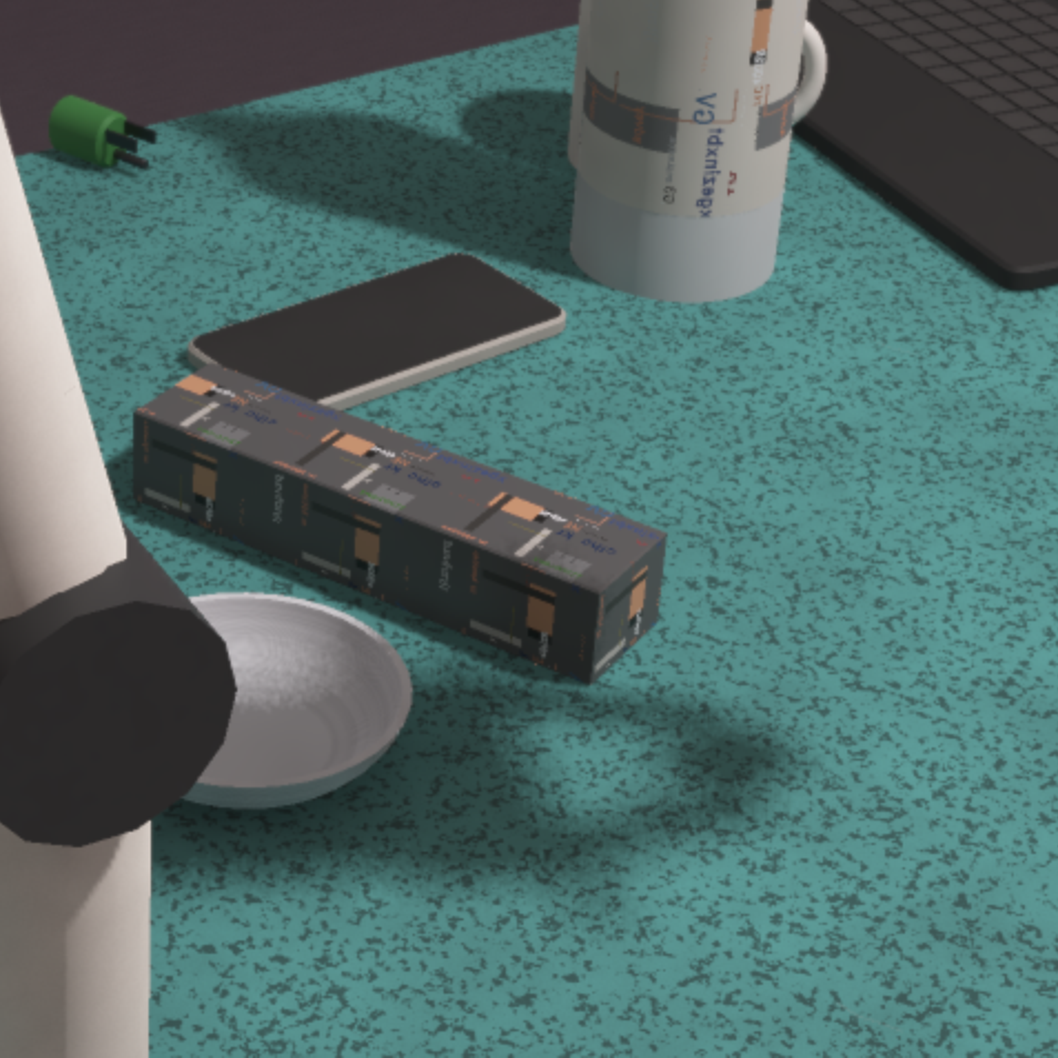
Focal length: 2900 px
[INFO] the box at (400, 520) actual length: 20 cm
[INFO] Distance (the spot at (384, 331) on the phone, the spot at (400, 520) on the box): 18.7 cm
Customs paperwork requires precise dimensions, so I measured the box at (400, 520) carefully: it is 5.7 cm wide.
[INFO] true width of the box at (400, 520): 5.7 cm
